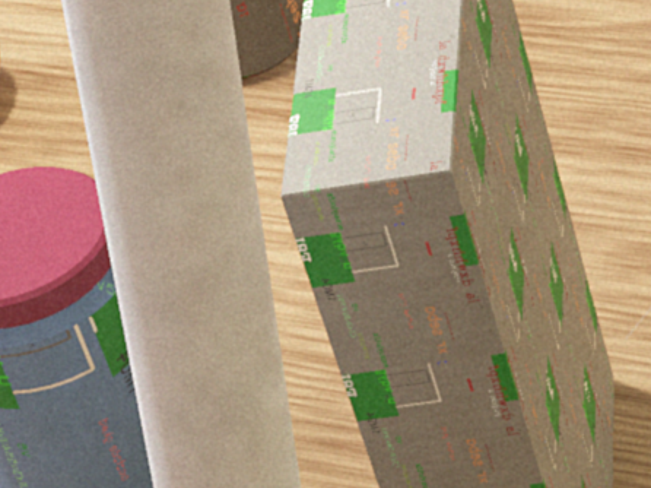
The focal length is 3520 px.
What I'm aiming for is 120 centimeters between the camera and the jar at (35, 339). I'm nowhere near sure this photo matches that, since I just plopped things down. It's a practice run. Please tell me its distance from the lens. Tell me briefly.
About 134.8 centimeters.
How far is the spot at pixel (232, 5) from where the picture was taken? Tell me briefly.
Roughly 157.8 centimeters from the viewpoint.
